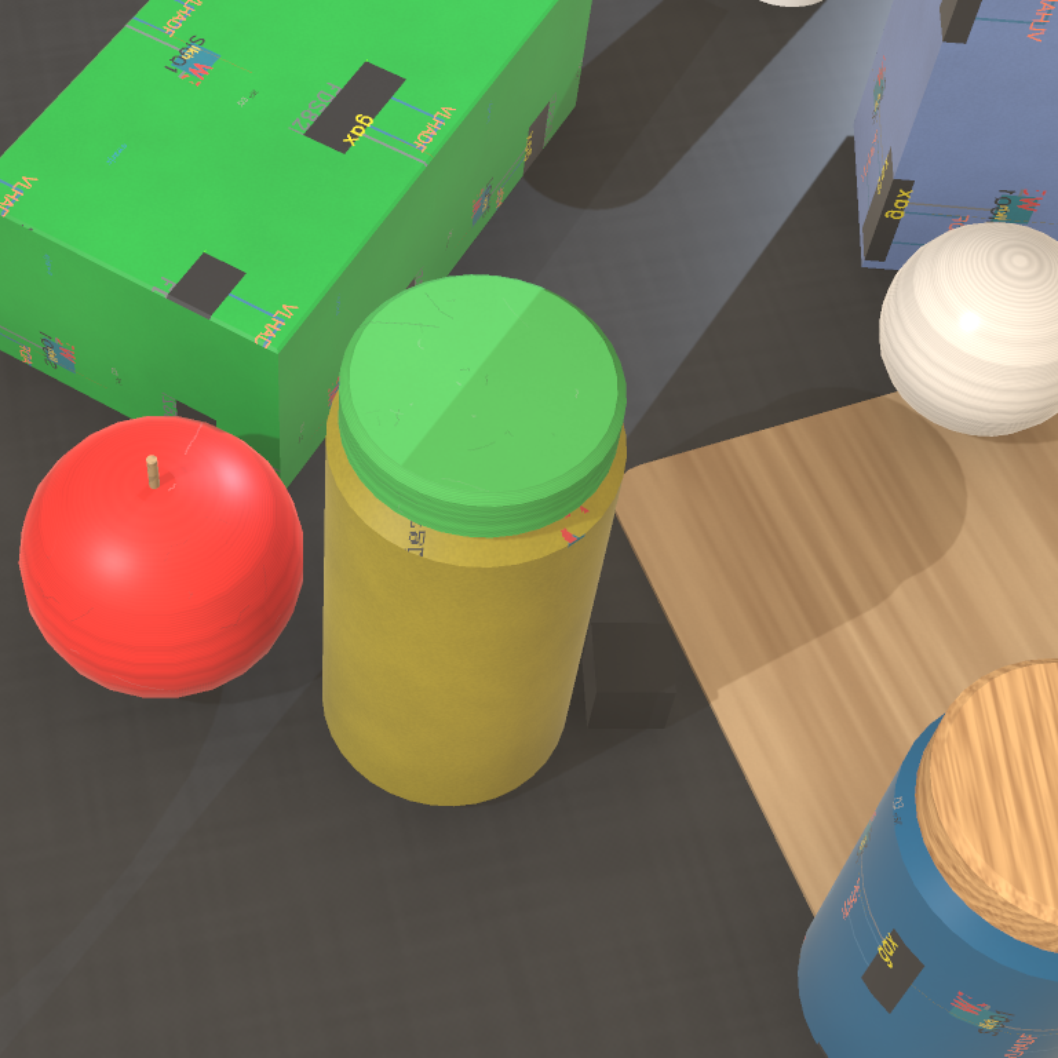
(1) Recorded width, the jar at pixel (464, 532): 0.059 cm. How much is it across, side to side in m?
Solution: Roughly 0.059 meters. The 0.059 cm figure must have the wrong number or unit.
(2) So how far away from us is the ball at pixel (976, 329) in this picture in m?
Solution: 0.514 meters.
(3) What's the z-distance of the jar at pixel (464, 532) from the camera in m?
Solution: 0.389 meters.
